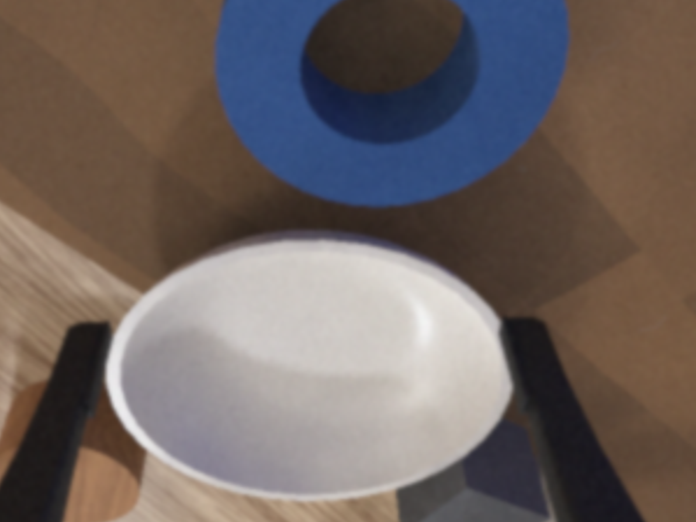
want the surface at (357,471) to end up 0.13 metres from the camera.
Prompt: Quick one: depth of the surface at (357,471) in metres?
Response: 0.223 metres

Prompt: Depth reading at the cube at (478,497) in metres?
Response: 0.213 metres

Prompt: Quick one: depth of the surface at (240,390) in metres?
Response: 0.217 metres

